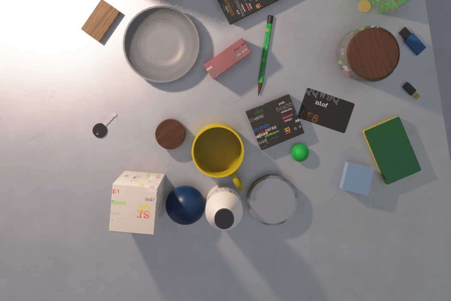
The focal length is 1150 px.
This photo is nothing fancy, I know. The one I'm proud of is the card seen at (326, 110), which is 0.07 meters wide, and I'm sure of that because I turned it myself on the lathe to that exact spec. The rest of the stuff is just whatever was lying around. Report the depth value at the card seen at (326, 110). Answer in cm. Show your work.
True span ≈ 7.0 cm (as stated)
Edge pixels: (320, 125), (331, 95)
Apparent span = √((331 − 320)² + (125 − 95)²) = 32 px
Distance = focal length × true span / apparent span = 1150 × 7.0 / 32 = 251.6 cm
